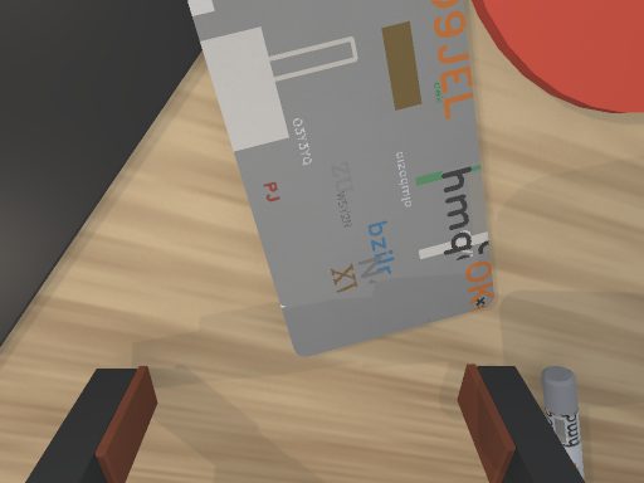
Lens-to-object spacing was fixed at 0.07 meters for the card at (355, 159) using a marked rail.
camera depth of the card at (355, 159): 0.07 meters
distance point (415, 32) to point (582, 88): 0.033 meters
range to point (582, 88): 0.07 meters
